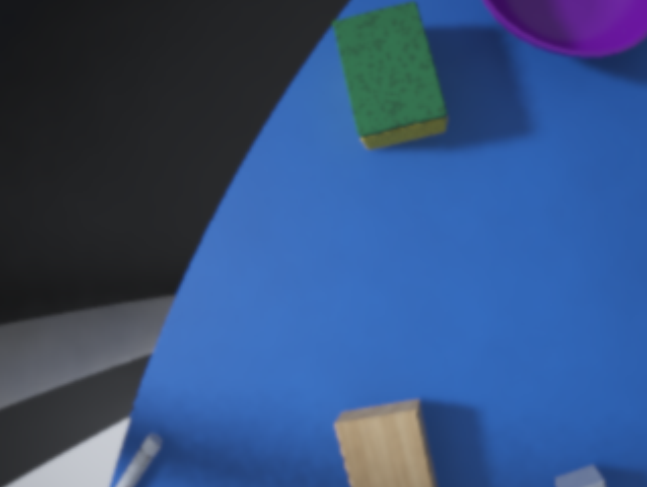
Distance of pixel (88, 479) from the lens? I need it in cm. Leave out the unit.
131.2
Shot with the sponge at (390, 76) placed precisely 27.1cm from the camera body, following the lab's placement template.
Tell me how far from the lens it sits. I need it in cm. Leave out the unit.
27.1
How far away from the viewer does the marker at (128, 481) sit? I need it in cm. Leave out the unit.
33.5
